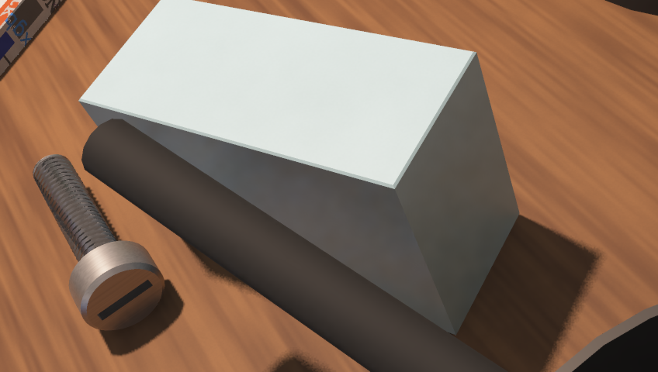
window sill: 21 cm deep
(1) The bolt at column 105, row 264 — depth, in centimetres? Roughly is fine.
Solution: 41 cm
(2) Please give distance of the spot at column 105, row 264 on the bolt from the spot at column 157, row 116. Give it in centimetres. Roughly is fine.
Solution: 8 cm
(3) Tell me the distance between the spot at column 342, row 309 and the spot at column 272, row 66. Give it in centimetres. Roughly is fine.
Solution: 12 cm
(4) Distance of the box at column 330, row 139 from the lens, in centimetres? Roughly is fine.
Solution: 33 cm
